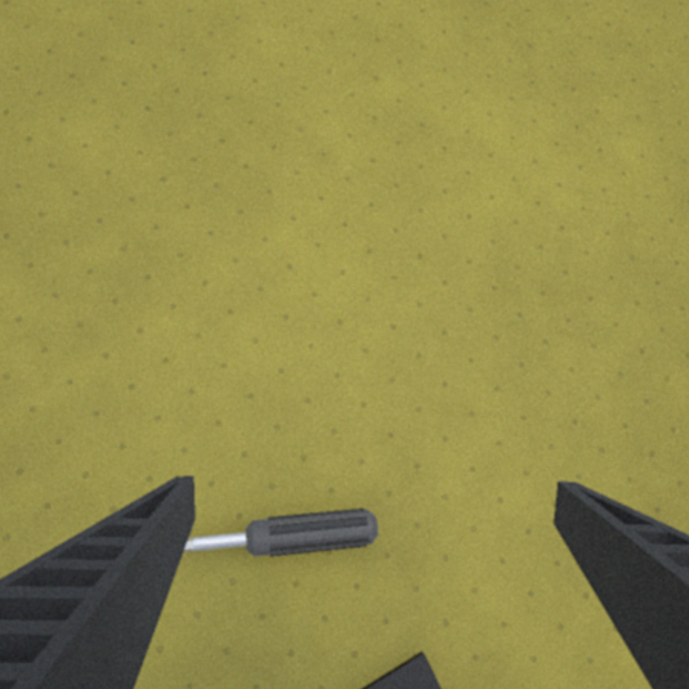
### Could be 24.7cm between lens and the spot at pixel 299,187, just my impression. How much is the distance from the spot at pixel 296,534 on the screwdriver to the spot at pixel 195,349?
Close to 9.9cm.

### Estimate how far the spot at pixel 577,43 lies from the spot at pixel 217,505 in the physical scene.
Looks like 35.1cm.

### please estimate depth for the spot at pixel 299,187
I'd estimate 30.8cm.

